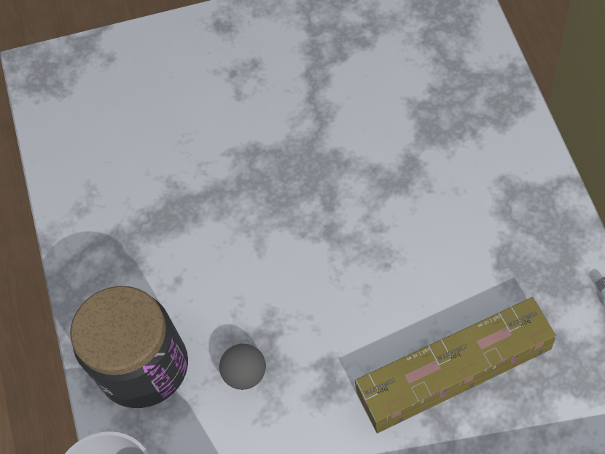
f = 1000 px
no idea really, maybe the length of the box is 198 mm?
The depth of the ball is 912 mm.
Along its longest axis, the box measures 190 mm.
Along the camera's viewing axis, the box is 923 mm out.
